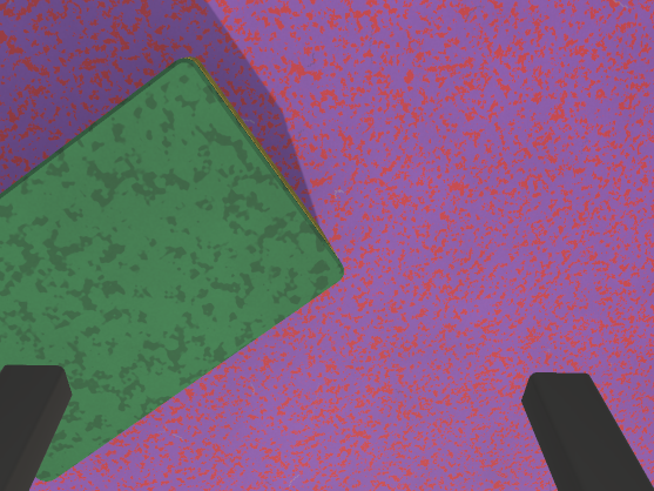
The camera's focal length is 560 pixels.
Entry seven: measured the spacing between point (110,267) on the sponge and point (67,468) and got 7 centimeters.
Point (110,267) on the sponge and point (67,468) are 7 centimeters apart.
